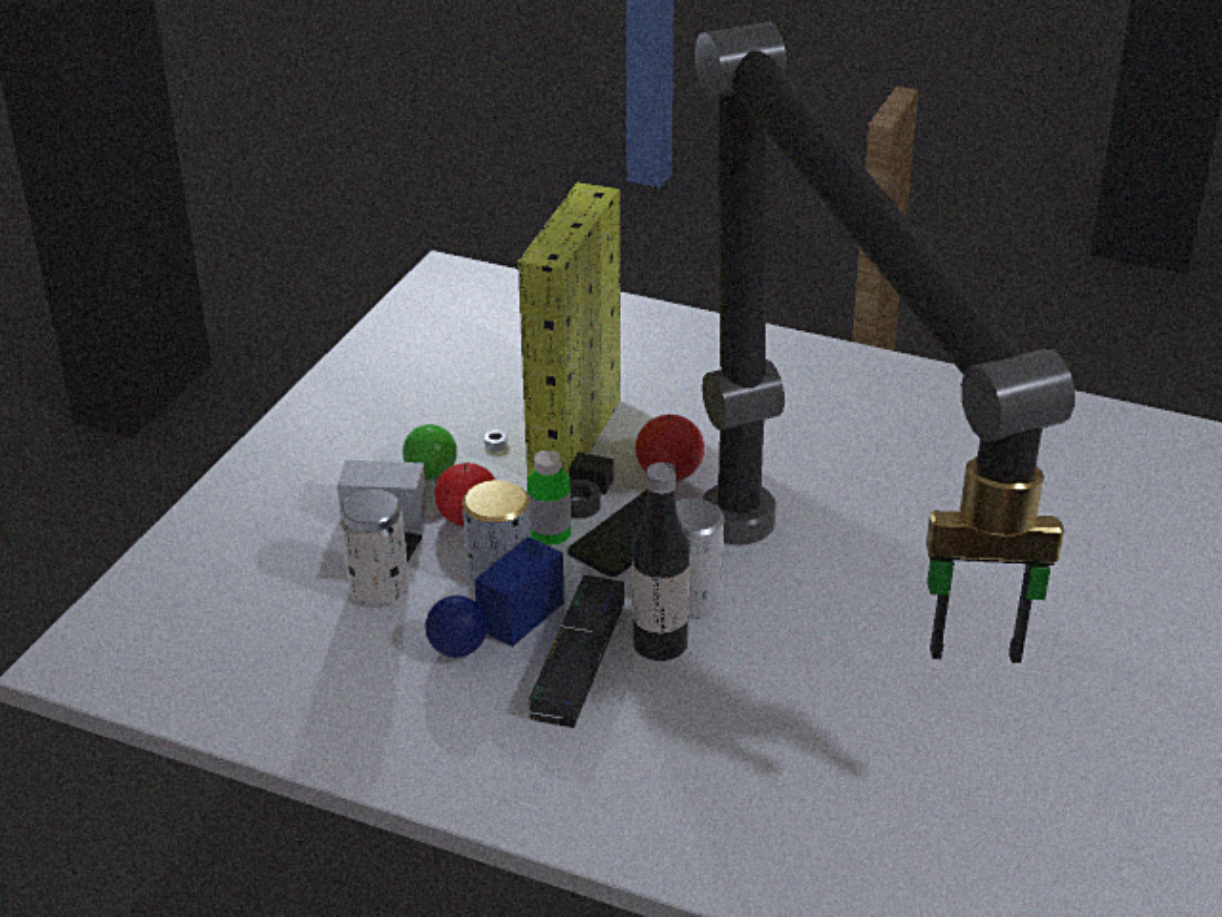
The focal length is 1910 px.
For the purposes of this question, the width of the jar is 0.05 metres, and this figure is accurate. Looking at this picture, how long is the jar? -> It's 0.1 metres long.
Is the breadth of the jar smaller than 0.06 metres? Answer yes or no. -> yes
